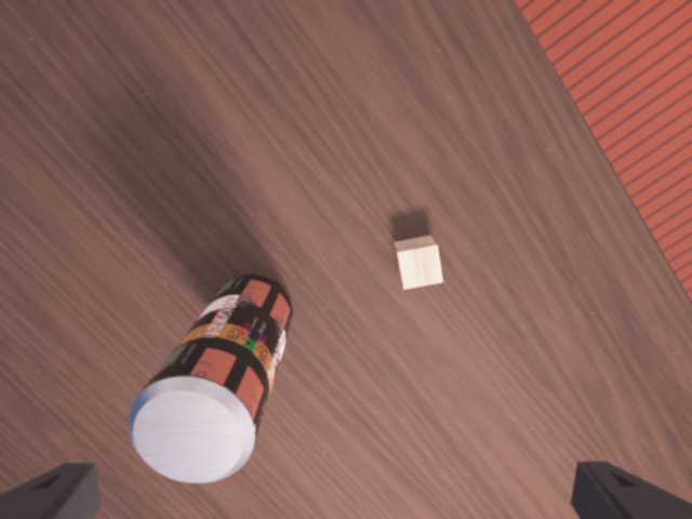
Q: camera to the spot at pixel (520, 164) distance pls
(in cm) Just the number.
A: 28
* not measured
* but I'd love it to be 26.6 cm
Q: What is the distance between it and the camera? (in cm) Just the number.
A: 28
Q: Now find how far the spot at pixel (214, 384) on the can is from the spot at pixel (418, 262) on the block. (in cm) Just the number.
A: 14.4
